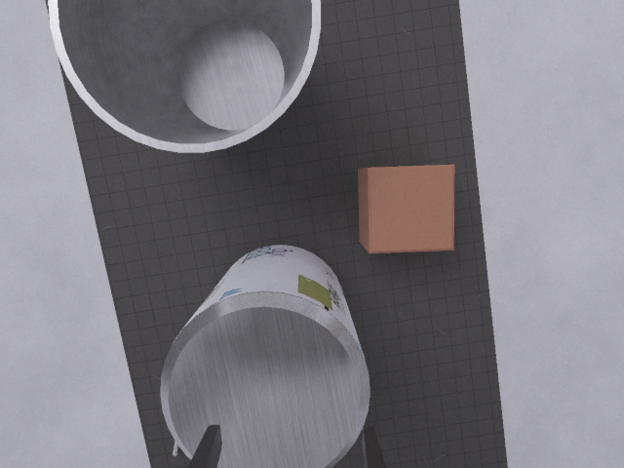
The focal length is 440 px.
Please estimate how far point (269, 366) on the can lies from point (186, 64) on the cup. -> Roughly 17 centimetres
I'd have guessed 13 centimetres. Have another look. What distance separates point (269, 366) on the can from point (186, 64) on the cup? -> Roughly 17 centimetres
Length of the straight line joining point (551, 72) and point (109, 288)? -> Roughly 28 centimetres
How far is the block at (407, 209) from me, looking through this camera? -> Roughly 21.2 centimetres
